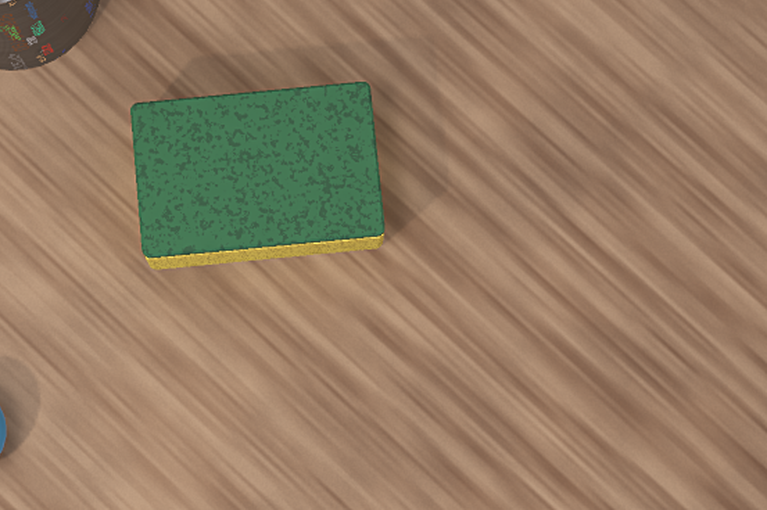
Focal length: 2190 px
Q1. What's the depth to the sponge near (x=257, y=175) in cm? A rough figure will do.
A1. 89 centimetres.

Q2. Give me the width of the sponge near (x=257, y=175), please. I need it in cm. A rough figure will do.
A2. 7 centimetres.

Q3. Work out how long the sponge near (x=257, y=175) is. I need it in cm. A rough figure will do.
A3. 10 centimetres.

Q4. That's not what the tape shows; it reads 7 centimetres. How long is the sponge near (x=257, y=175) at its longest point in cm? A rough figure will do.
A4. 7 centimetres.

